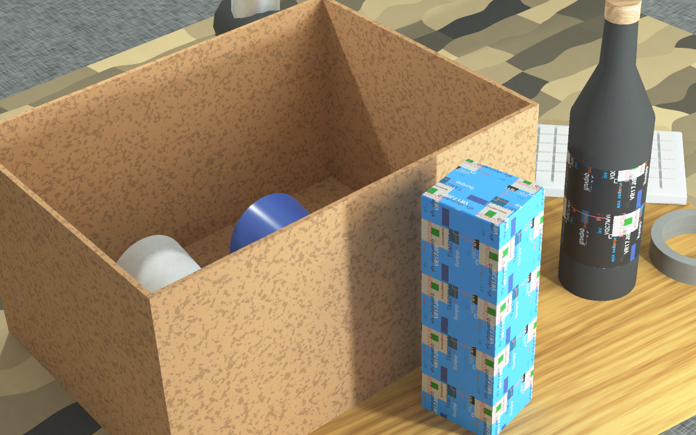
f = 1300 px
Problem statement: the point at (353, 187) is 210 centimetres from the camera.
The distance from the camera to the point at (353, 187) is 210 centimetres.
